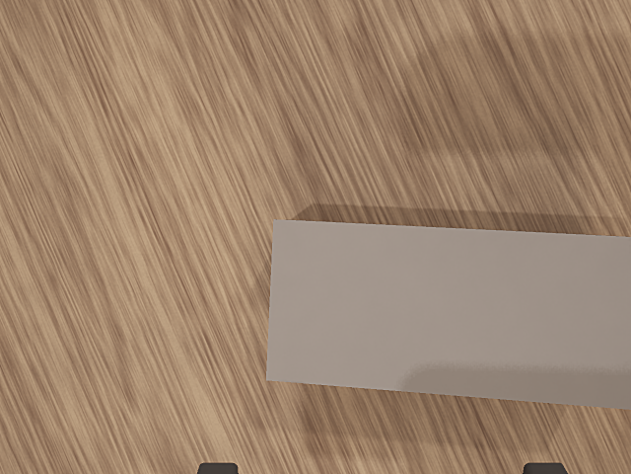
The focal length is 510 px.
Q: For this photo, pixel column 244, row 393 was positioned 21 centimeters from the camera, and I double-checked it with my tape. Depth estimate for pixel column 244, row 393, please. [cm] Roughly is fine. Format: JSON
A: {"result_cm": 21}
